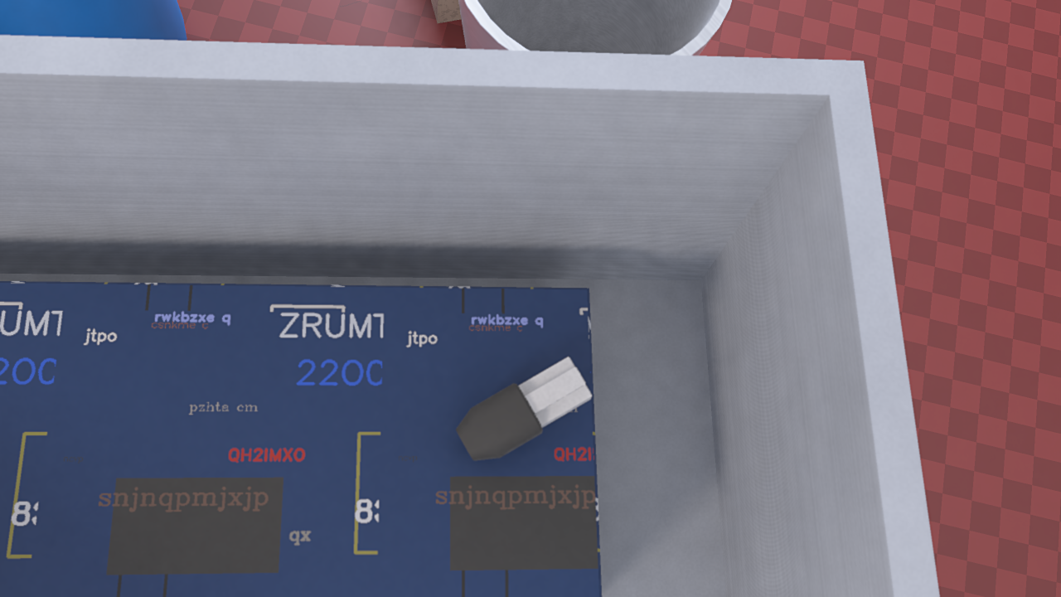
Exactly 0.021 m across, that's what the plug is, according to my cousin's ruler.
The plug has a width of 0.021 m.
